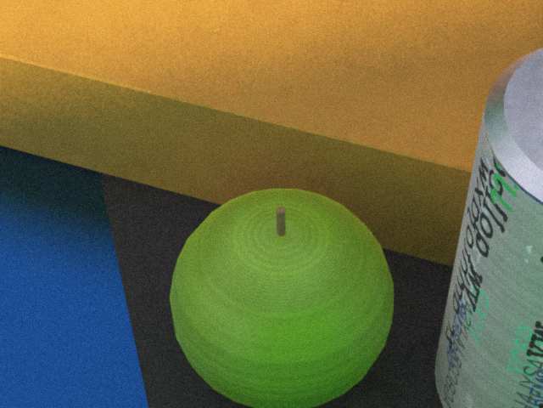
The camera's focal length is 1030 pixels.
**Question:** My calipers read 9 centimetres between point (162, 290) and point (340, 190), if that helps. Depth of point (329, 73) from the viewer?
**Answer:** It's 45.1 centimetres away.

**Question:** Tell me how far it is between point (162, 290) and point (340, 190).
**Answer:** 9 centimetres

